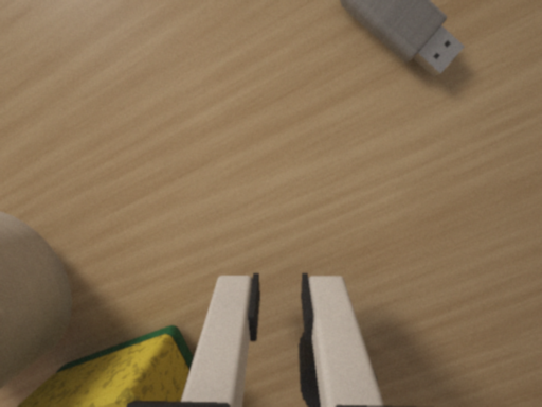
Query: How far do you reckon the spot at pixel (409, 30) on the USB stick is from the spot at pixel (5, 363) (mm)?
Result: around 206 millimeters
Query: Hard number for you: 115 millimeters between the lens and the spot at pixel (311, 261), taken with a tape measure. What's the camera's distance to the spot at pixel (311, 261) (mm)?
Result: 115 millimeters
